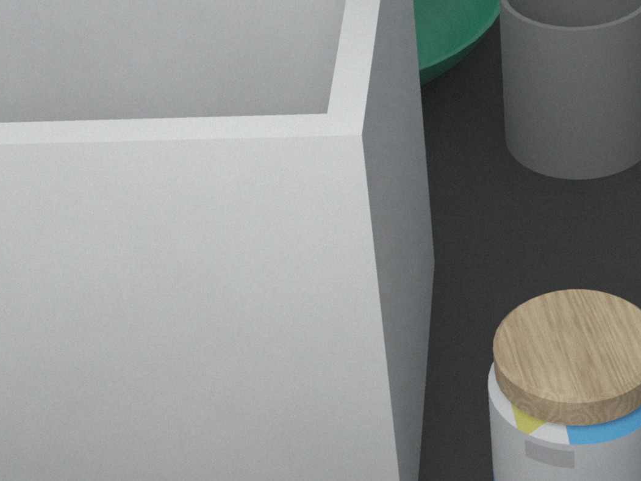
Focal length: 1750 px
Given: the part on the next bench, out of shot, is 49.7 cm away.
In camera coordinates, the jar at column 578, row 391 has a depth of 61 cm.
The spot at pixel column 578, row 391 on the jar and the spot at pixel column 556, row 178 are 30.2 cm apart.
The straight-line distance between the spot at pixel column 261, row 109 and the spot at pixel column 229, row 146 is 22.2 cm.
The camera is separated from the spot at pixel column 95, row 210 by 59.6 cm.
